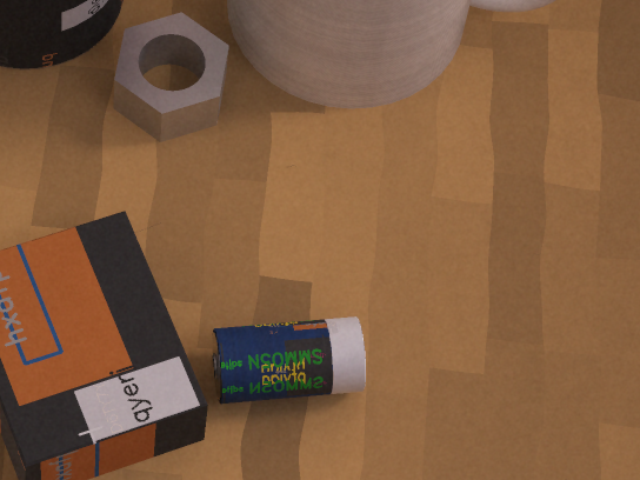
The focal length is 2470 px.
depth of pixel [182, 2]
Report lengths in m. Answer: 0.933 m.
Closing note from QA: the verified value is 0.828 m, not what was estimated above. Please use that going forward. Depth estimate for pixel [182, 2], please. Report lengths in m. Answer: 0.828 m.
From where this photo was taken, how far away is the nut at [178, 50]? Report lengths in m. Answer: 0.808 m.
